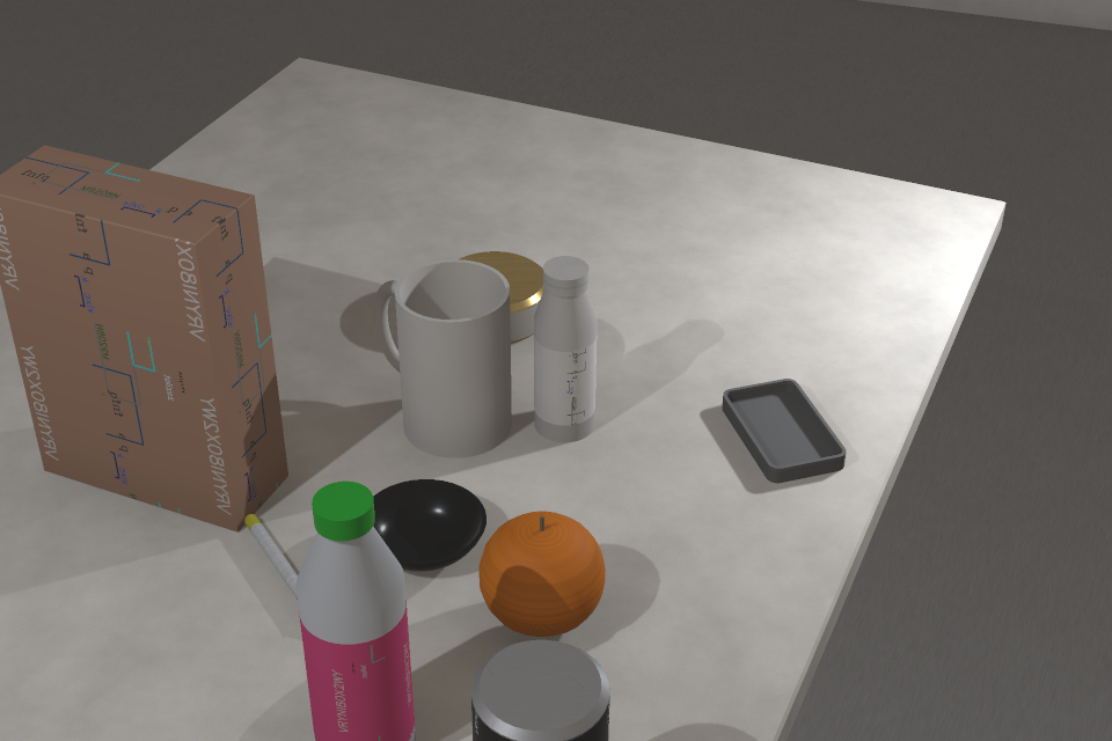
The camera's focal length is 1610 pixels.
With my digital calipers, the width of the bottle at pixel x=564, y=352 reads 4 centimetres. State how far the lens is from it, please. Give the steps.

Real size ~ 4.0 cm, as given
Opposite edges: (534, 349), (595, 349)
Size in pixels = 595 - 534 = 61 px
Distance = focal length * real size / size in pixels = 1610 * 4.0 / 61 = 105.6 cm
